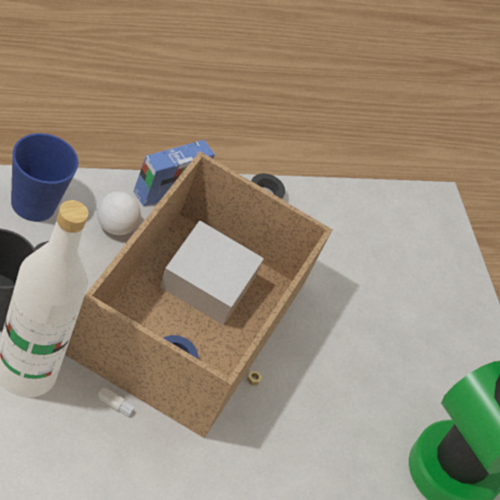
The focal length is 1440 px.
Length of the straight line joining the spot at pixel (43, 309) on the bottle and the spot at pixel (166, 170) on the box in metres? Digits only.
0.39
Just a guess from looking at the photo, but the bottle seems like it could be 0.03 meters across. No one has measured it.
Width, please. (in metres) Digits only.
0.07
